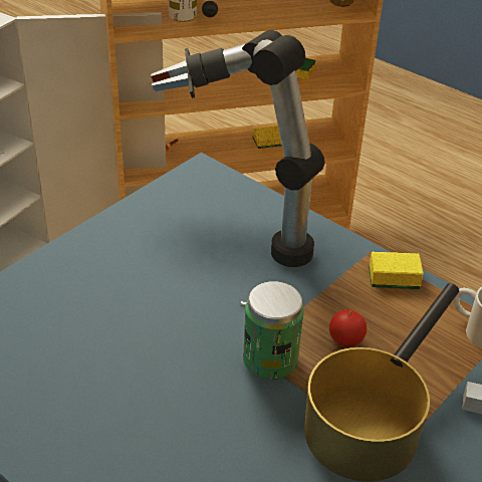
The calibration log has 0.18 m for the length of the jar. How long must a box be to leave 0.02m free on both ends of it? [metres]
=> 0.22m
